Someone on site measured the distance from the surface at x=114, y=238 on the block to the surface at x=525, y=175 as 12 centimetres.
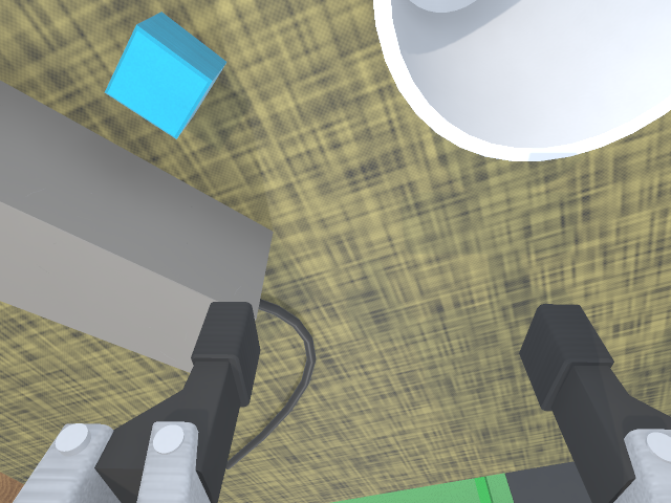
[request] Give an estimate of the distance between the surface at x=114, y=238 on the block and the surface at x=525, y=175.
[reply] 12 centimetres
